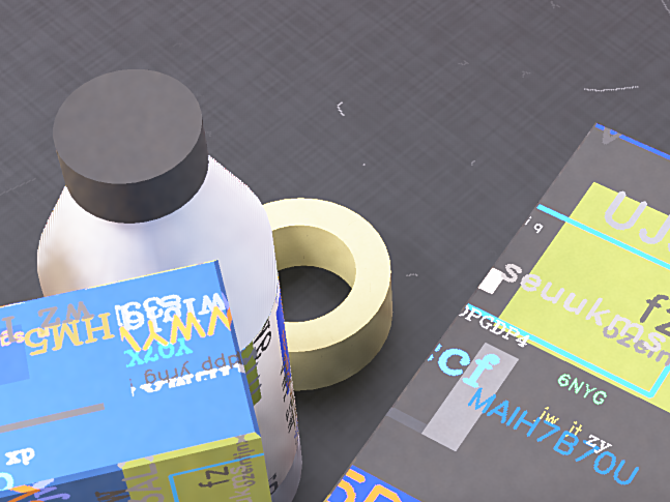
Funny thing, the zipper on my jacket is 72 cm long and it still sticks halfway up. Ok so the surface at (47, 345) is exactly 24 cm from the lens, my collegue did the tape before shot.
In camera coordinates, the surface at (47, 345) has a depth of 24 cm.
